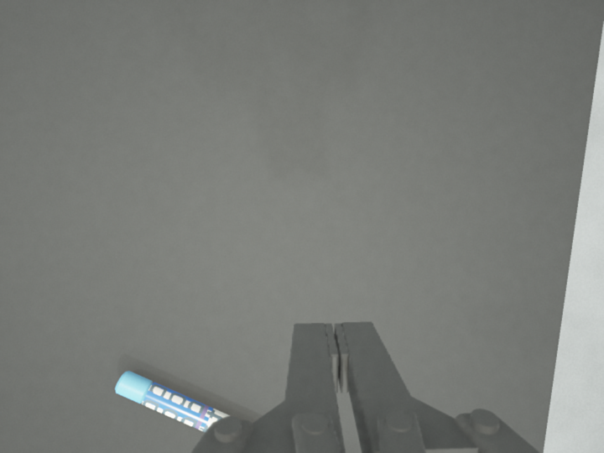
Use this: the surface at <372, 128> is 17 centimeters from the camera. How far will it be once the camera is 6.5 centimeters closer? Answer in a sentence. That comes to 10.5 centimeters.
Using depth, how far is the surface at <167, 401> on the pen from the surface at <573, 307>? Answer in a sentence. Between the surface at <167, 401> on the pen and the surface at <573, 307>, the distance is 17.7 centimeters.
